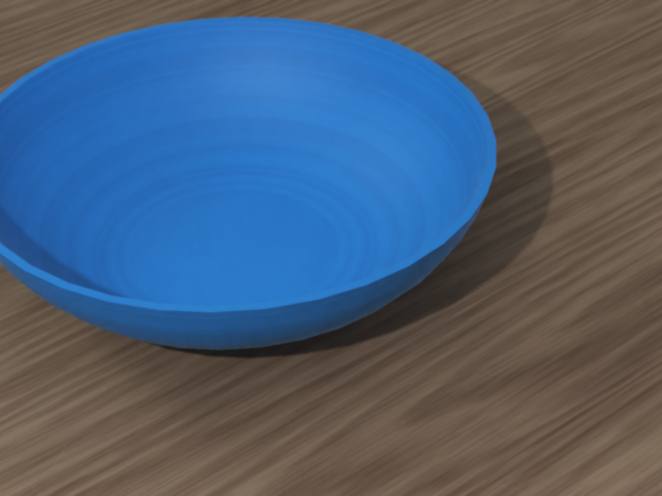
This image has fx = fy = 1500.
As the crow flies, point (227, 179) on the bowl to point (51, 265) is 0.087 meters.
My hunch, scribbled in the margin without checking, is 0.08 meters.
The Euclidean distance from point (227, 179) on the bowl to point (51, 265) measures 0.087 meters.
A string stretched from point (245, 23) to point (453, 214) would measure 0.126 meters.
